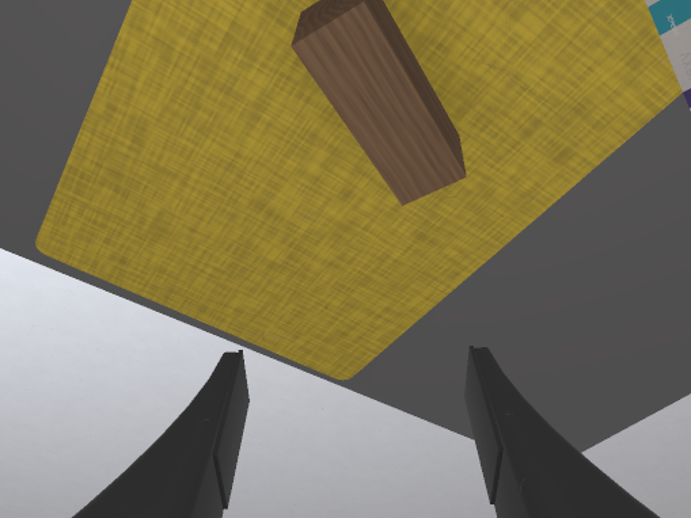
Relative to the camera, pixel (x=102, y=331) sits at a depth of 1930 millimeters.
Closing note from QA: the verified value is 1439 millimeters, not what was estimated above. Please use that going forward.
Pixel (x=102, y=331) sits 1439 millimeters from the camera.
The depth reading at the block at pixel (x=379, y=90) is 182 millimeters.
